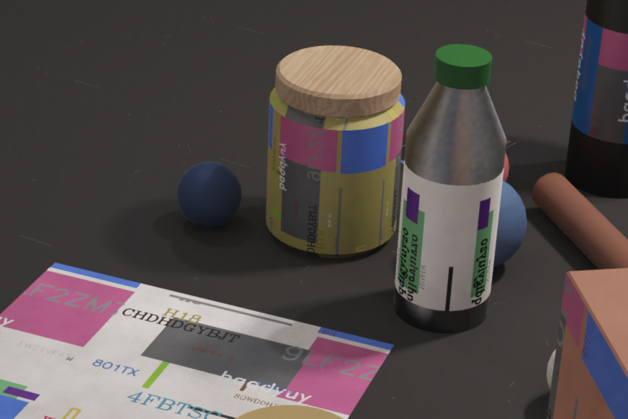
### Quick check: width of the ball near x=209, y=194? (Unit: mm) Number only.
39

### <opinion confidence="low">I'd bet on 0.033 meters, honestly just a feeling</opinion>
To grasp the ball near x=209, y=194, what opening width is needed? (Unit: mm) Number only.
39

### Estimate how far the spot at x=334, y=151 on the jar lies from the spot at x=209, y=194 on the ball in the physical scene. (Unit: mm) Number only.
90

